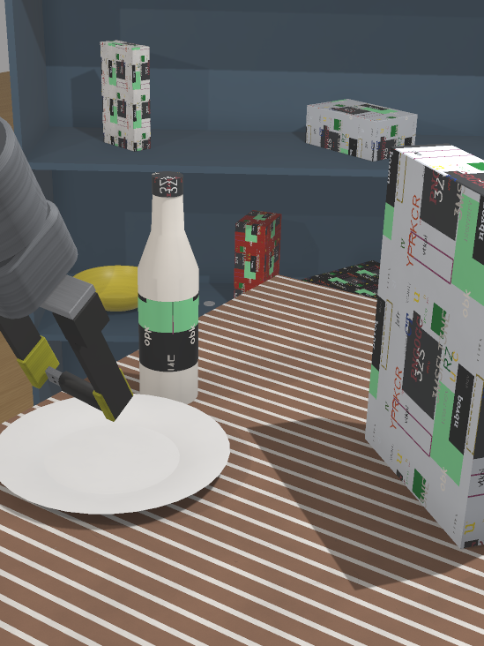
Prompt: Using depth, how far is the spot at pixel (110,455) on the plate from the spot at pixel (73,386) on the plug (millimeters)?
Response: 308mm

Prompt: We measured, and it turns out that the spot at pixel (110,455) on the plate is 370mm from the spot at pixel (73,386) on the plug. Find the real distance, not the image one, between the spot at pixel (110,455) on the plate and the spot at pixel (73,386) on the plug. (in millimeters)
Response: 370mm

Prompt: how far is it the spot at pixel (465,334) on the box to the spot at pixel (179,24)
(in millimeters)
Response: 1571mm

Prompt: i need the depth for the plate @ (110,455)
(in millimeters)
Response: 1102mm

